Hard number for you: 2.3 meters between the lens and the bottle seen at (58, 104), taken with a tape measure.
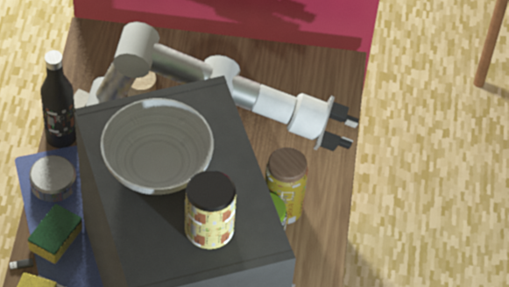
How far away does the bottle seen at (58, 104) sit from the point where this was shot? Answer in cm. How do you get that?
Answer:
Distance = 230.0 cm (from the question)
Answer: 230.0 cm
